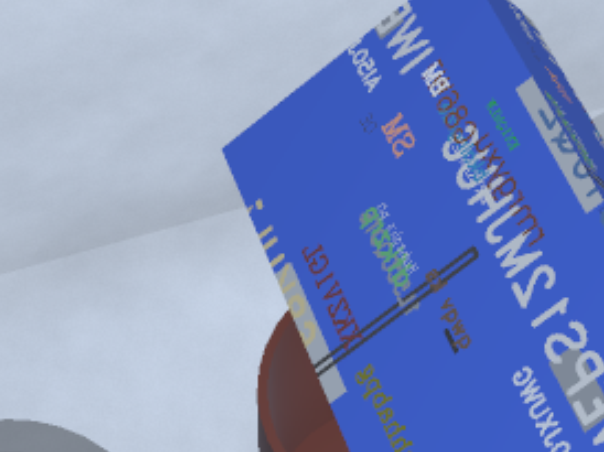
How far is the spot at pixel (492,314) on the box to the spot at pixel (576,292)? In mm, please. ~24 mm
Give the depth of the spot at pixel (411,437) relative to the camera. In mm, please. ~553 mm
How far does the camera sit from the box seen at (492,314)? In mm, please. ~553 mm
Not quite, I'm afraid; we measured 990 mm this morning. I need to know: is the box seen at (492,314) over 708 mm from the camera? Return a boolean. True
